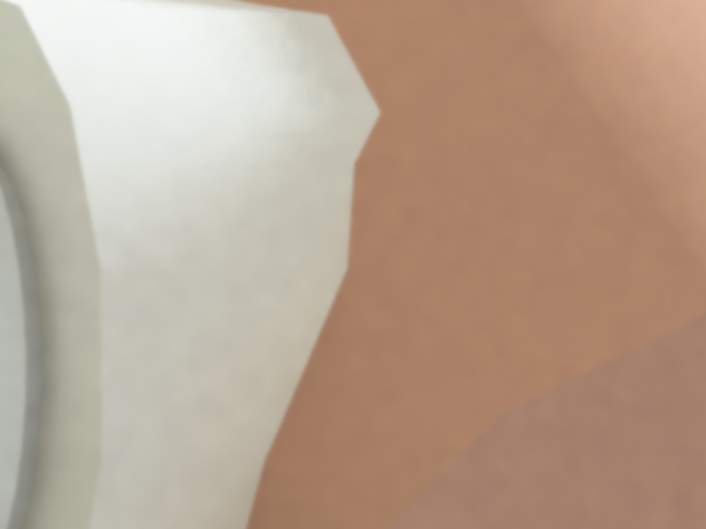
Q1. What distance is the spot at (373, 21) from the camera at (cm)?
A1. 44.2 centimeters, roughly.

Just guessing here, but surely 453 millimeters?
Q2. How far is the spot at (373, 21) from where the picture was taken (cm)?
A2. Roughly 44.2 centimeters.

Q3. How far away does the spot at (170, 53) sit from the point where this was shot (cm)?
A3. About 43 centimeters from the camera.

